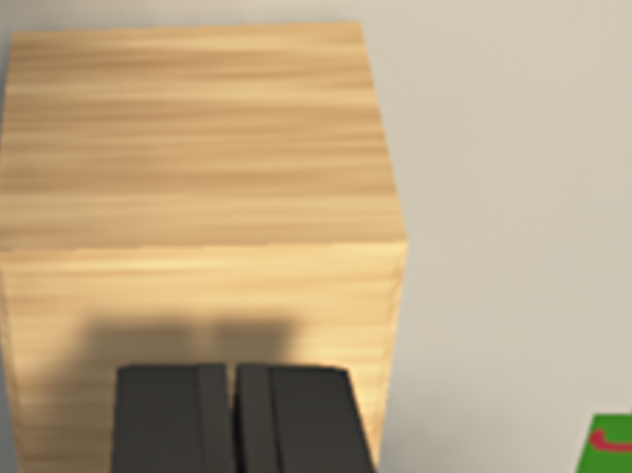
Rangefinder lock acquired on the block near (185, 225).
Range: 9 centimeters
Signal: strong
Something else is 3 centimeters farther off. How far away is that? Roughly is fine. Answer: That comes to 12 centimeters.
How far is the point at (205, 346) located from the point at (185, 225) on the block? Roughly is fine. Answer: 1 centimeter
